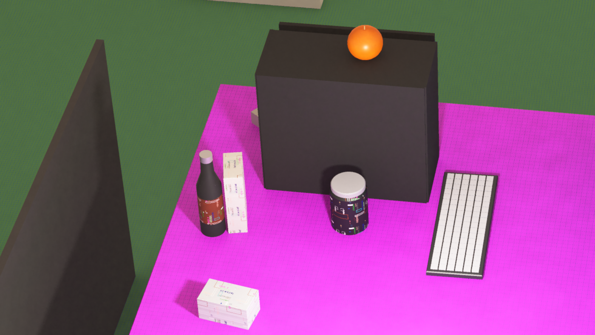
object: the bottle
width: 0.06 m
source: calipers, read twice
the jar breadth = 0.09 m
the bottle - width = 0.06 m
